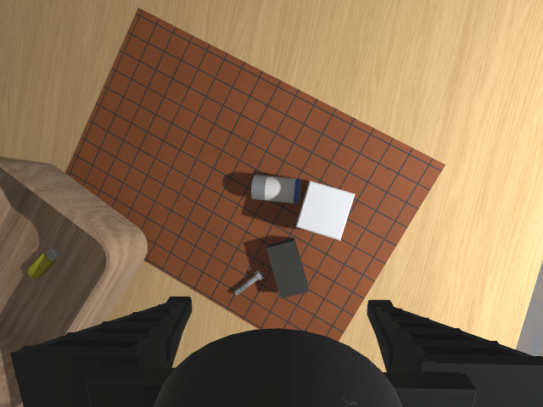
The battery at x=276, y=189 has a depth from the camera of 0.33 m.
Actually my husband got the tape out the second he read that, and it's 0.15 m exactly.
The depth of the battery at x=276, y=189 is 0.15 m.
